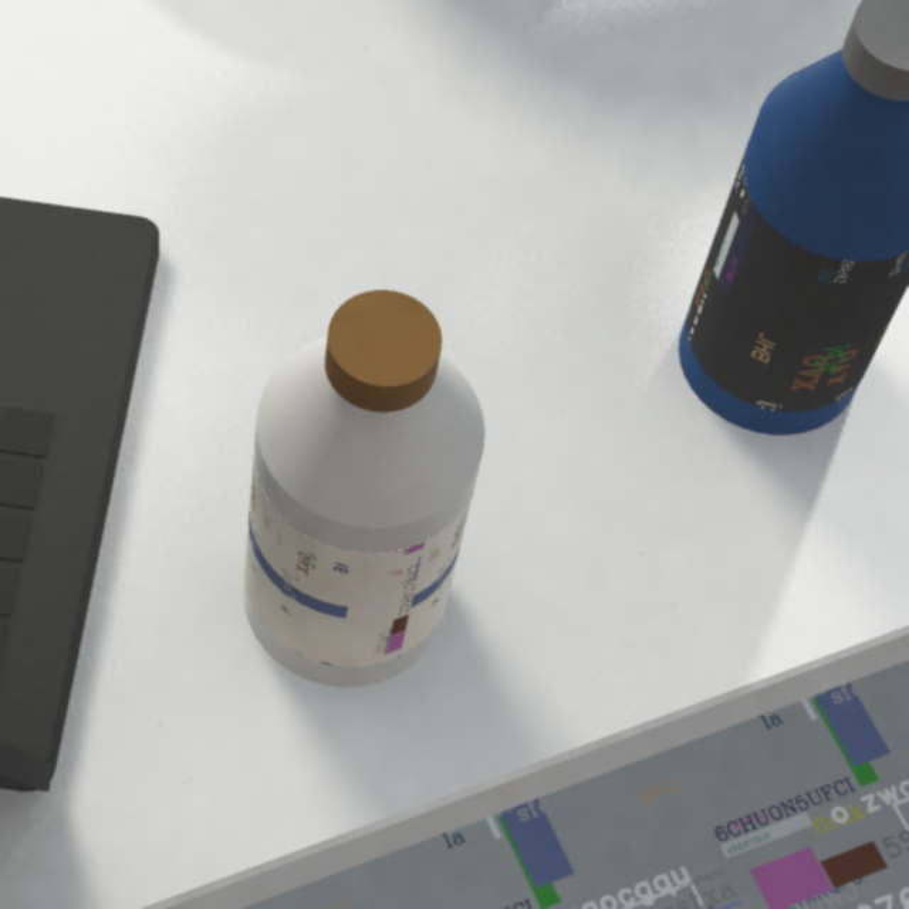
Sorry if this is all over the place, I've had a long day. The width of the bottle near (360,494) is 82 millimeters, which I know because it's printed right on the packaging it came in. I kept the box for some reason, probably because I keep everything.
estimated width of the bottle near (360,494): 82 millimeters
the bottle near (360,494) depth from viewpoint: 844 millimeters
